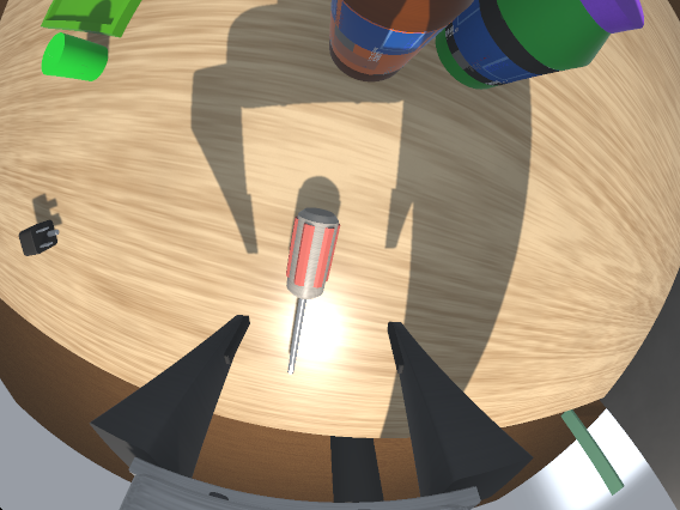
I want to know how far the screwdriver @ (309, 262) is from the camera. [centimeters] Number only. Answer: 13.7
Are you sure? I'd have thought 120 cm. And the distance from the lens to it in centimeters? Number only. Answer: 13.7
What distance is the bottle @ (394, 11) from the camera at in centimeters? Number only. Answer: 4.9
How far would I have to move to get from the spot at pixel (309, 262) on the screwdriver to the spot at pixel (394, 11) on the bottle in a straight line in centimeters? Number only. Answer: 11.6
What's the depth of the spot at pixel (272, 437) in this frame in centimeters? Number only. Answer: 120.4
